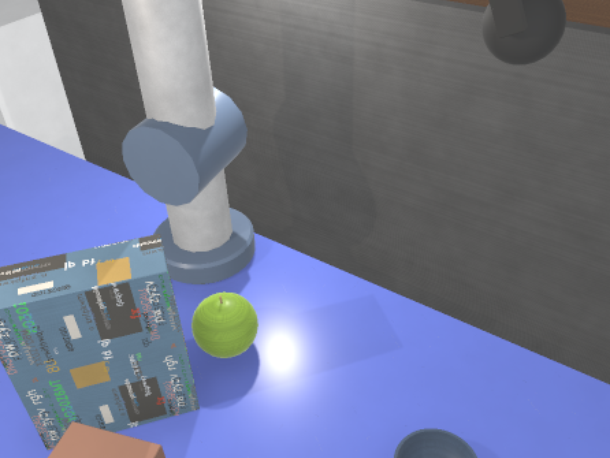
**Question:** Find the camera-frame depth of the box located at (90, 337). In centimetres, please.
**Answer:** 55.9

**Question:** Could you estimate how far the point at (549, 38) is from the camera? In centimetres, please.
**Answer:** 49.8

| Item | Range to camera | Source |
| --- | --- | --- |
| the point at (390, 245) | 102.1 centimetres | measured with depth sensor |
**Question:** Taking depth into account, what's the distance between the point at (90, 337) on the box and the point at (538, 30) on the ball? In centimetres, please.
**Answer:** 46.2

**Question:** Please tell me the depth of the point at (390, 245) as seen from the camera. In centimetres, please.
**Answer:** 102.1

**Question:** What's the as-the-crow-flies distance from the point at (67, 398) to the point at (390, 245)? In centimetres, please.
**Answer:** 58.1

